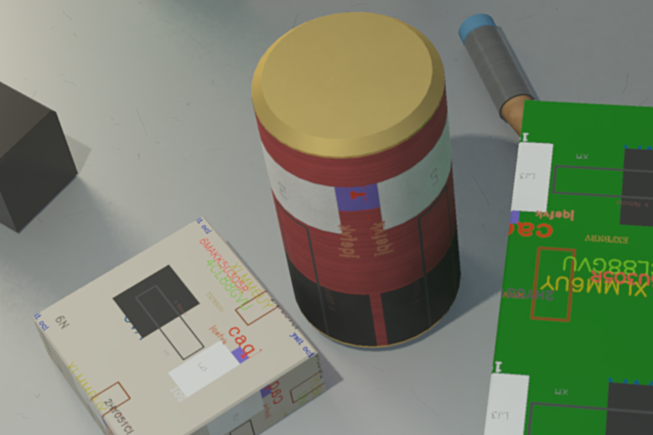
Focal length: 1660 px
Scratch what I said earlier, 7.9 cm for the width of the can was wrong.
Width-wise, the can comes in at 6.4 cm.
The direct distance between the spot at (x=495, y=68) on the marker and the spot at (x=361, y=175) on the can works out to 16.5 cm.
